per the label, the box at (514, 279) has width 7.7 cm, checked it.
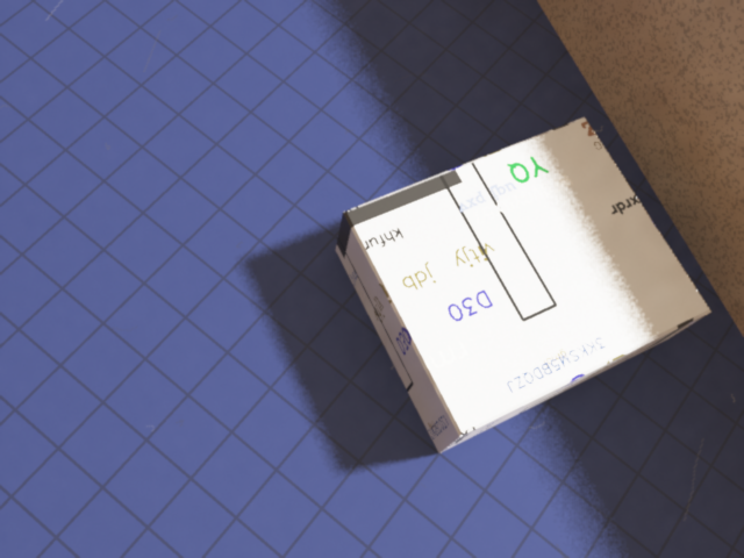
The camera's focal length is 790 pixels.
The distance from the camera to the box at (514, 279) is 19.6 cm.
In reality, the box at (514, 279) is 7.7 cm wide.
